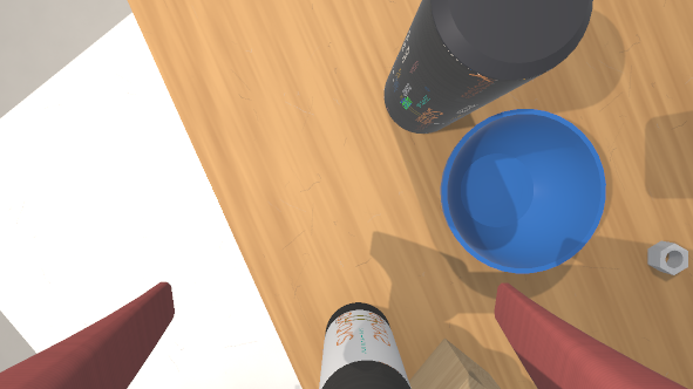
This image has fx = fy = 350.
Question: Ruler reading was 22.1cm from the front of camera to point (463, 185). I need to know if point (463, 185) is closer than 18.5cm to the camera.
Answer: no

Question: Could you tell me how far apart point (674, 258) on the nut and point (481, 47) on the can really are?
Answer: 22.8cm

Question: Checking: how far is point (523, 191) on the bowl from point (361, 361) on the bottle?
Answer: 14.7cm

